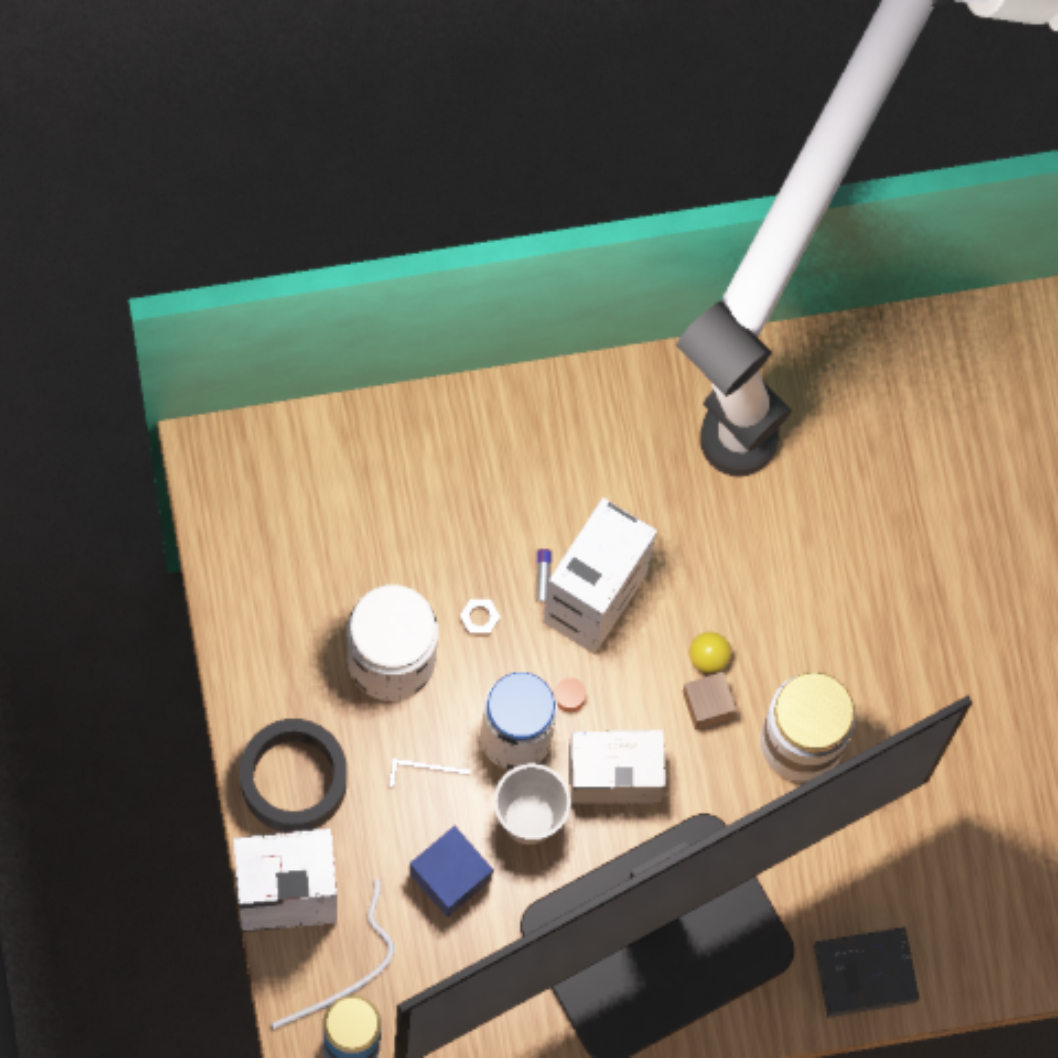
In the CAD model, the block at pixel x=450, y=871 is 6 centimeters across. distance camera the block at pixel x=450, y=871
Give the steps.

Real size ≈ 6.0 cm (from the question)
Opposite edges: (426, 893), (475, 849)
Size in the image = √((475 − 426)² + (893 − 849)²) = 66 px
Focal length ≈ 5120 px
Depth = focal length × real size / size in the image = 5120 × 6.0 / 66 = 465.5 cm
